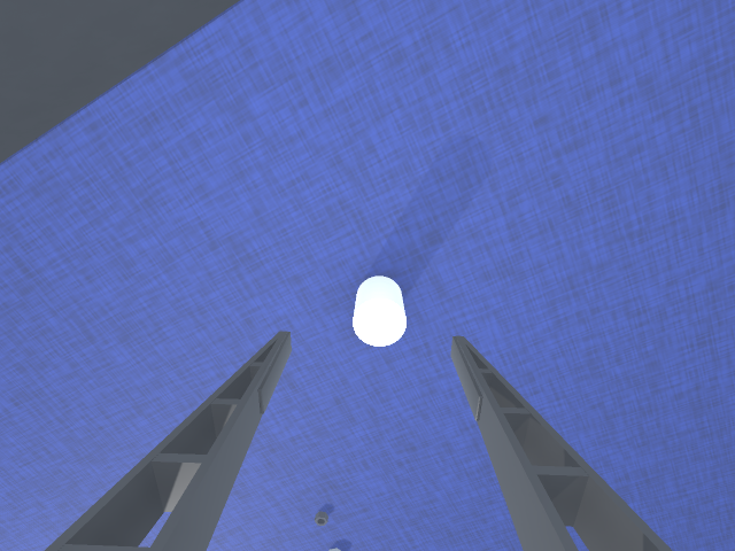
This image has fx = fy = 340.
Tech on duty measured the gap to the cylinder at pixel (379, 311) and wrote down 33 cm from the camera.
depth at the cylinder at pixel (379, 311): 33 cm.
